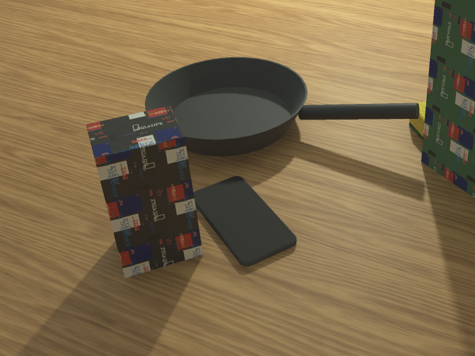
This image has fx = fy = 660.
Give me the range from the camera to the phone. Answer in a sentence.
The distance from the camera to the phone is 80.3 cm.
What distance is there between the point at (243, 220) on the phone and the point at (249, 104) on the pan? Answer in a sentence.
Going straight from the point at (243, 220) on the phone to the point at (249, 104) on the pan covers 27.9 cm.
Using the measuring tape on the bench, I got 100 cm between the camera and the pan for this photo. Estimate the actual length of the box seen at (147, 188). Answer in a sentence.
Along its longest axis, the box seen at (147, 188) measures 17.1 cm.
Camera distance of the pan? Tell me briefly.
The pan is at a depth of 100 cm.
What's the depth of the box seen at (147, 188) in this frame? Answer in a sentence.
The z-distance from the camera to the box seen at (147, 188) is 66.4 cm.
